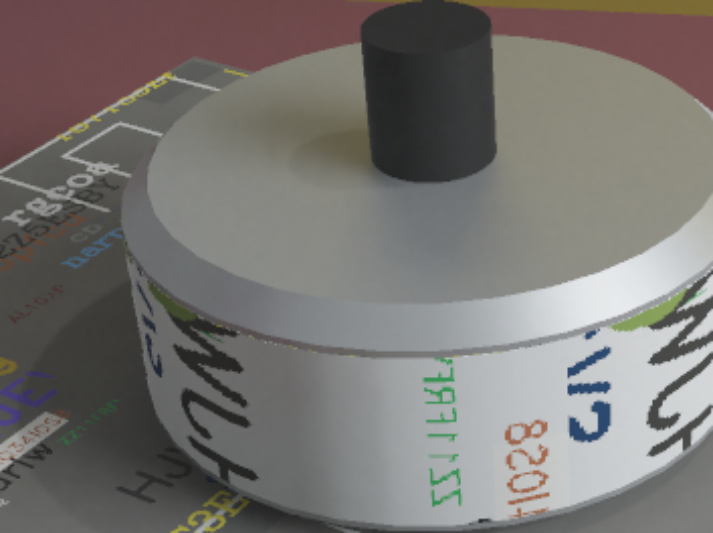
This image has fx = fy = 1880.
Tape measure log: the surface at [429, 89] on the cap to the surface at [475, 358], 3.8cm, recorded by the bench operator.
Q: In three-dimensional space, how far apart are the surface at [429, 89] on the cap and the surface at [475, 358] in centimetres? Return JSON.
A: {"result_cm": 3.8}
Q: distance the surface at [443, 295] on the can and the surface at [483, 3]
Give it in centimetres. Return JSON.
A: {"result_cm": 23.3}
